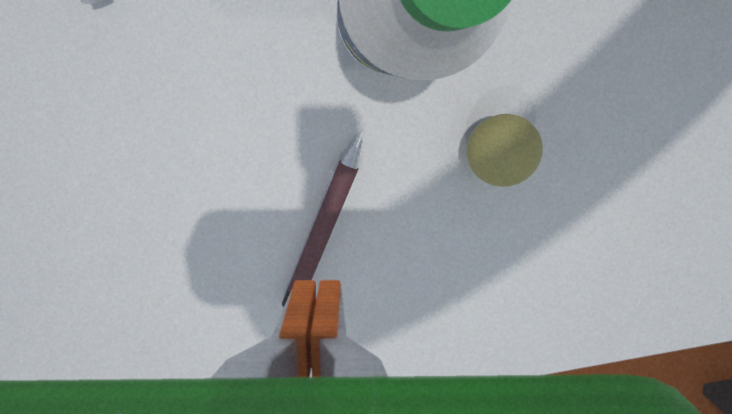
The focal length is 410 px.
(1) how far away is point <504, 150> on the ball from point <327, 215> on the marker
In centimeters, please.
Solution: About 10.3 cm
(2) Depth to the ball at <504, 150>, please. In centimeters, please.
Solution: About 20.9 cm
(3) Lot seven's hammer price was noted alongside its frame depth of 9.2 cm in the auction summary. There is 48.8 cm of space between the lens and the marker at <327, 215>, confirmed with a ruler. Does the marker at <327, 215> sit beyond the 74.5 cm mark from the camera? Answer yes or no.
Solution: No
